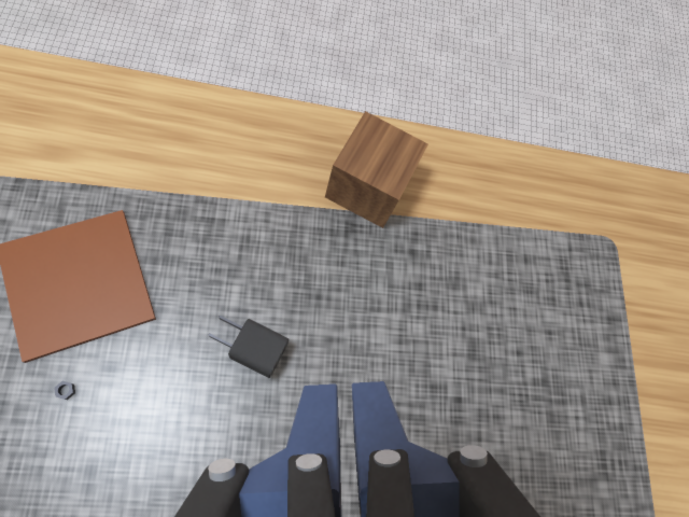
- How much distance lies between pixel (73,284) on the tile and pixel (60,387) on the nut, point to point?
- 2.5 in
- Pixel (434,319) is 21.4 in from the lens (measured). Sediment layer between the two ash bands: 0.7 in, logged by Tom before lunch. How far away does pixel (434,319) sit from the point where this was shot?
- 21.4 in
